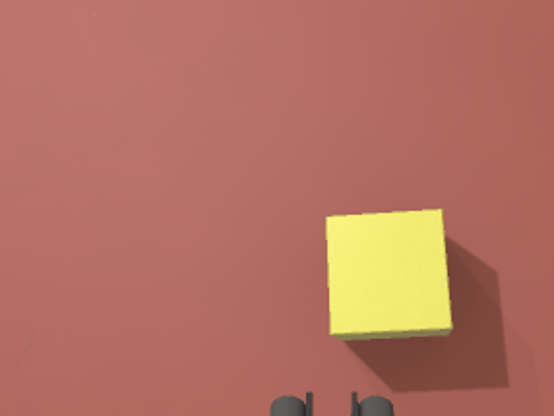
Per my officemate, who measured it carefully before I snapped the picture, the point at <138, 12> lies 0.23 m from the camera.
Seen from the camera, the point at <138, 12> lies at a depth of 0.23 m.
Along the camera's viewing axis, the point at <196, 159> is 0.22 m out.
